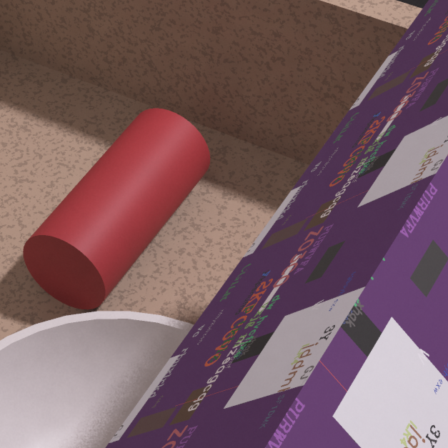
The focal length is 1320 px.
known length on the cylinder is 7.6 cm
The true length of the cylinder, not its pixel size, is 7.6 cm.
